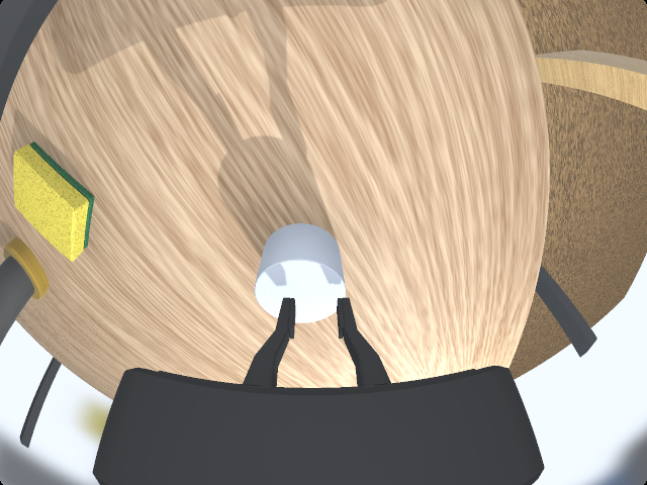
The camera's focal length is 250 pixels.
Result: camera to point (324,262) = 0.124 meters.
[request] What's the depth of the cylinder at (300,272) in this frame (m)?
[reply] 0.124 meters
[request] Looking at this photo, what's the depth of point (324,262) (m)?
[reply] 0.124 meters
